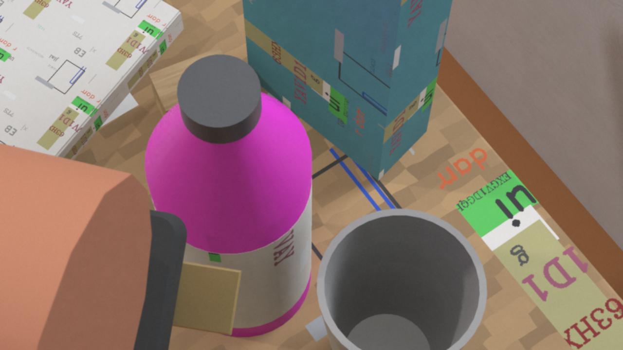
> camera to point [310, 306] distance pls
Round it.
roughly 0.58 m
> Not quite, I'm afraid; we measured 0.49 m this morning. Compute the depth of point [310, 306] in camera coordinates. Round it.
0.49 m
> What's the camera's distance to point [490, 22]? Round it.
roughly 1.1 m
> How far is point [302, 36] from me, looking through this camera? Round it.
roughly 0.46 m
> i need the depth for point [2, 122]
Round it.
roughly 0.51 m
